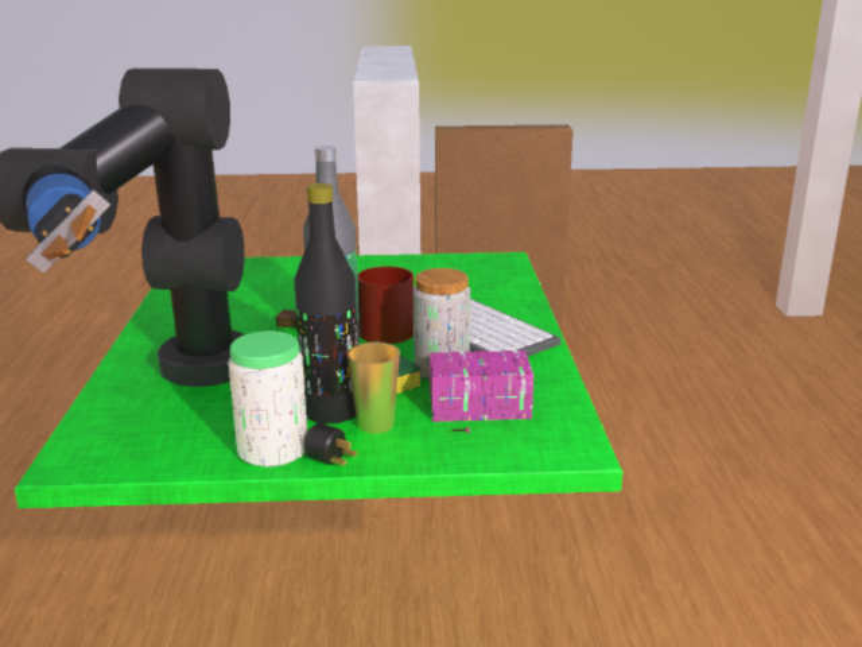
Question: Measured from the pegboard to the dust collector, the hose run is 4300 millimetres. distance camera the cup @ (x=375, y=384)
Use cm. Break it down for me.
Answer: Physical span ≈ 5.3 cm
Edges: (353, 388), (396, 388)
Apparent span = 396 - 353 = 43 px
Focal length ≈ 910 px
Depth = focal length * physical span / apparent span = 910 * 5.3 / 43 = 112.2 cm
